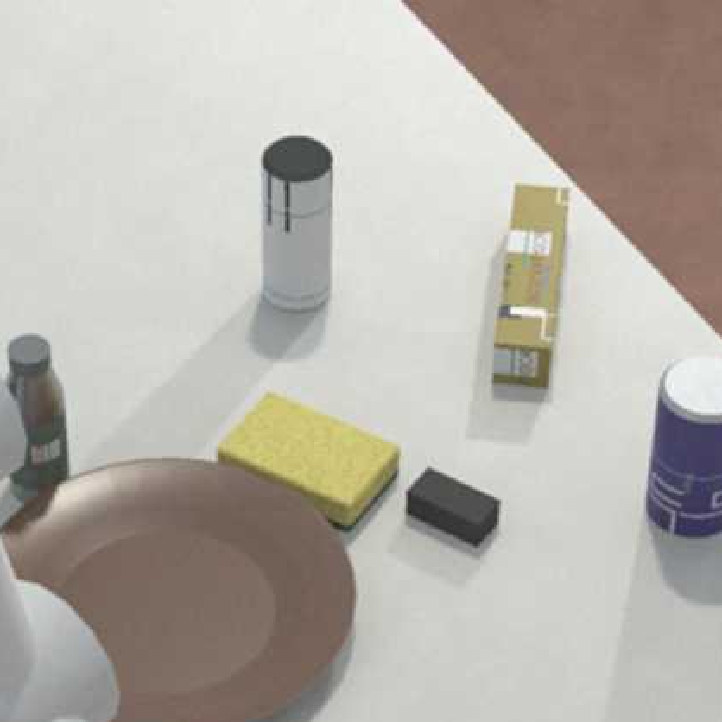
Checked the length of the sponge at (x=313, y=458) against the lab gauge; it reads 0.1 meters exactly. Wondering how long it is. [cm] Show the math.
Real size ≈ 10.0 cm (from the question)
Answer: 10.0 cm
